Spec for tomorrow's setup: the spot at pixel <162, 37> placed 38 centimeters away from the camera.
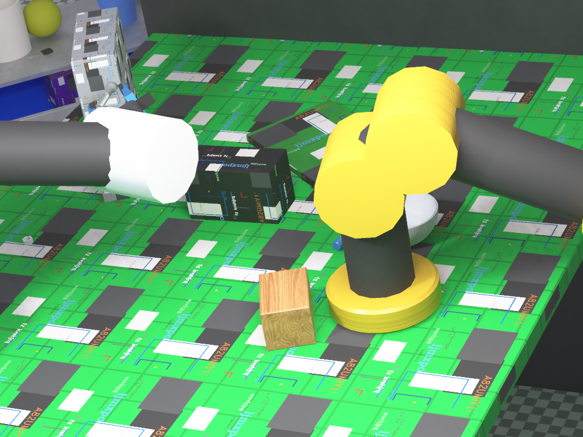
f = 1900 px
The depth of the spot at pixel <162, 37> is 315 centimeters.
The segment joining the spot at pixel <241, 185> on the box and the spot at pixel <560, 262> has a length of 45 centimeters.
